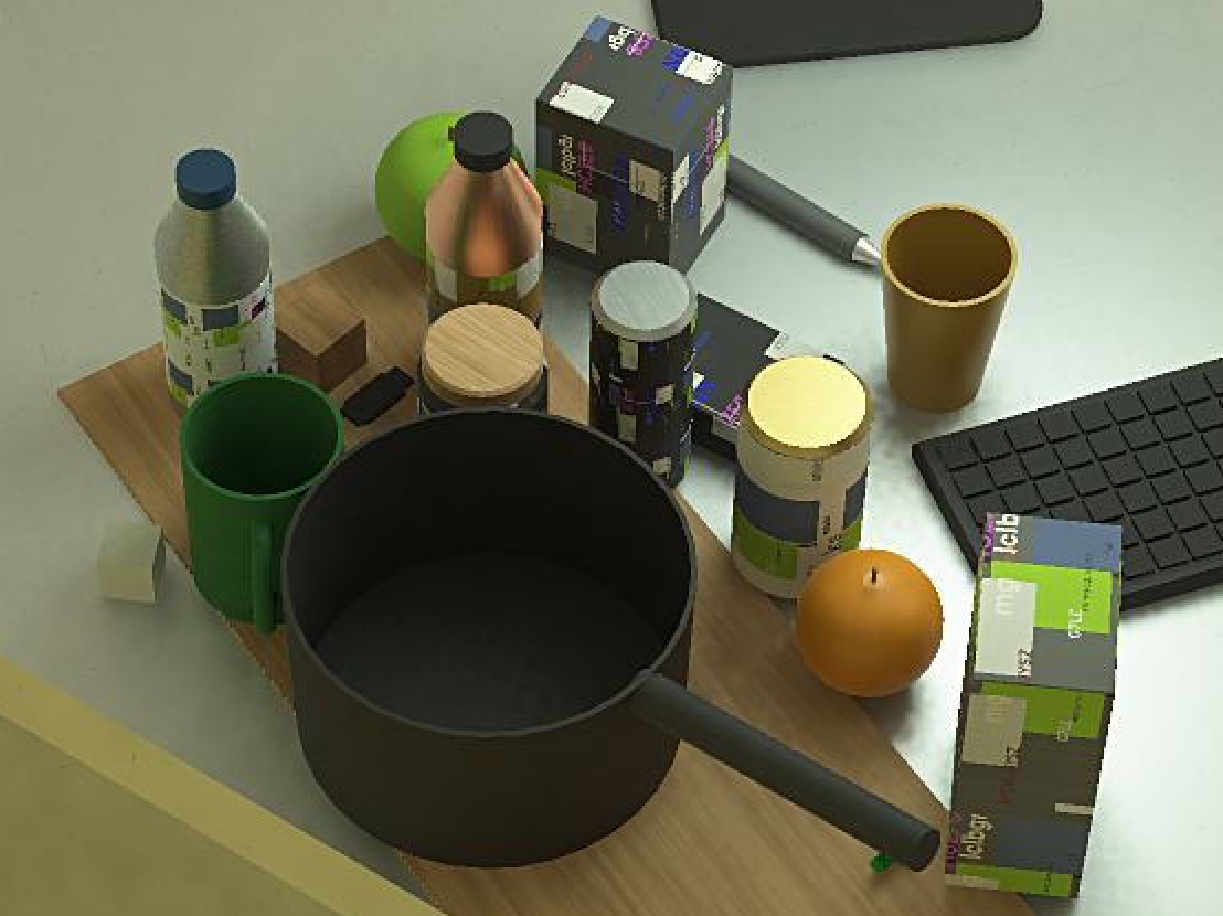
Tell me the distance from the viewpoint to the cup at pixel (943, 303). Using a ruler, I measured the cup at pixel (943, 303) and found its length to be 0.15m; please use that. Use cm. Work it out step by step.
Real span ≈ 15.0 cm (from the question)
Edges: (949, 204), (949, 411)
Span in the image = 411 - 204 = 207 px
Focal length ≈ 4340 px
Distance from the camera = focal length · real span / span in the image = 4340 · 15.0 / 207 = 314.5 cm
